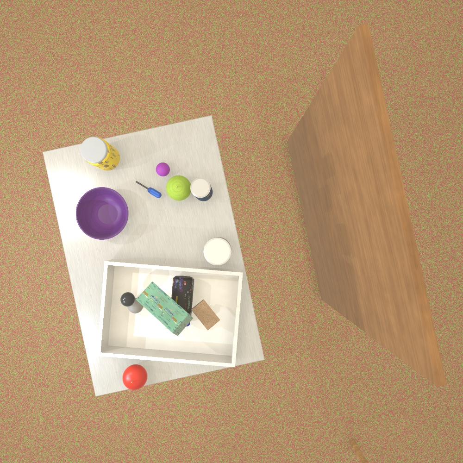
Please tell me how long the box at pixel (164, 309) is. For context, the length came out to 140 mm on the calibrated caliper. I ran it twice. 140 mm
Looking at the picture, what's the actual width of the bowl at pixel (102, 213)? 141 mm
